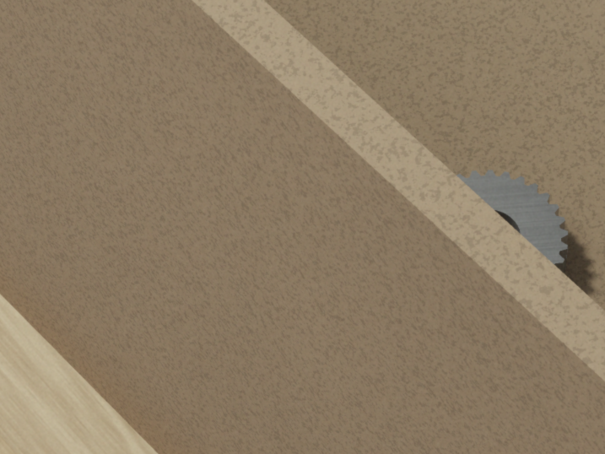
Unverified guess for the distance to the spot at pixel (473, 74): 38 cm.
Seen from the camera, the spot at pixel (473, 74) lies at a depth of 66.4 cm.
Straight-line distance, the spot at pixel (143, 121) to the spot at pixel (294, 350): 4.4 cm.
